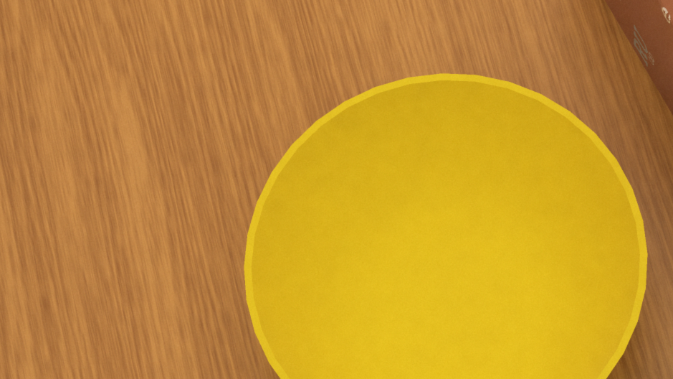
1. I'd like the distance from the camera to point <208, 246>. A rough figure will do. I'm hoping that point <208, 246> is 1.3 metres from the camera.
approximately 1.05 metres
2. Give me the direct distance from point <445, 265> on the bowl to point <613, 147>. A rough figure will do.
approximately 0.09 metres
